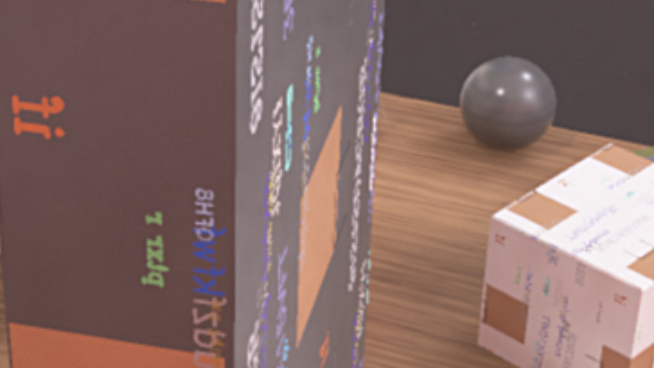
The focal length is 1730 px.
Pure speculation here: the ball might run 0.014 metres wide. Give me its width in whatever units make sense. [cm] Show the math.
Depth ≈ 77.3 cm
Opposite edges: (460, 105), (554, 105)
Span in pixels = 554 - 460 = 94 px
Physical span = depth · span in pixels / focal length = 77.3 · 94 / 1730 = 4.2 cm
